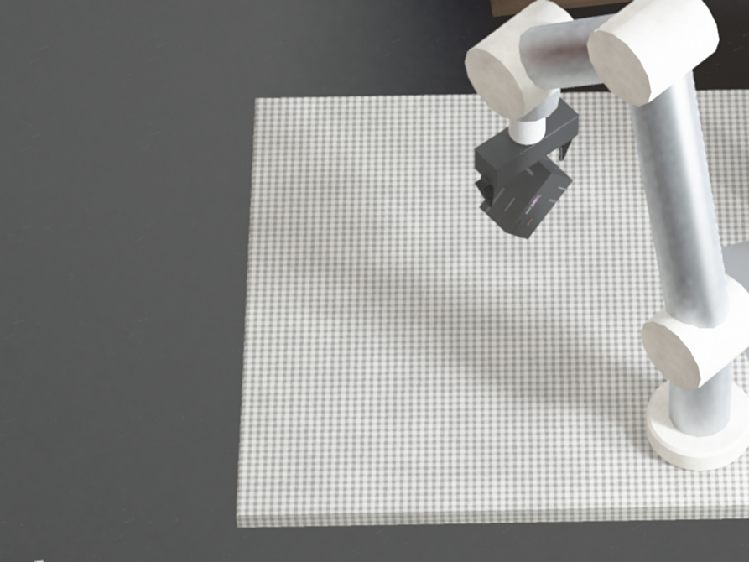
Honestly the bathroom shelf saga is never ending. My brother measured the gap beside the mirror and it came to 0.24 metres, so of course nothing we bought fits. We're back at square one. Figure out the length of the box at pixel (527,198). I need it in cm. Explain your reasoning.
Distance from the camera ≈ 488.8 cm
Edge pixels: (499, 226), (556, 164)
Size in the image = sqrt((556 - 499)^2 + (226 - 164)^2) = 84 px
Focal length ≈ 3960 px
Actual size = distance from the camera * size in the image / focal length = 488.8 * 84 / 3960 = 10.4 cm
